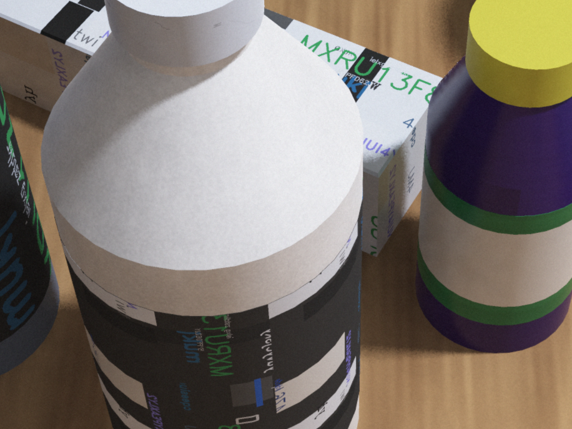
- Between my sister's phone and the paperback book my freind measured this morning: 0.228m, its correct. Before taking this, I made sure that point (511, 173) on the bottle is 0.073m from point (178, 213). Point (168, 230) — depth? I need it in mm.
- Around 200 millimetres.
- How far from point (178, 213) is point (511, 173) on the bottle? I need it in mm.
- 73 millimetres.
